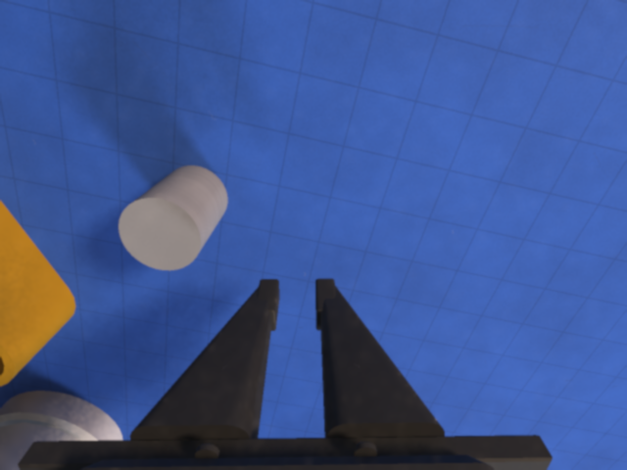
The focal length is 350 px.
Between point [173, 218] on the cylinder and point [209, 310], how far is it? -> around 9.3 cm
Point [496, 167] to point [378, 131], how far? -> around 6 cm
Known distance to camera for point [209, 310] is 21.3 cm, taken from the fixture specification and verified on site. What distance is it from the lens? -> 21.3 cm
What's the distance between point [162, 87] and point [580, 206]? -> around 20.9 cm
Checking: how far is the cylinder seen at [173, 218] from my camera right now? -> around 13.7 cm
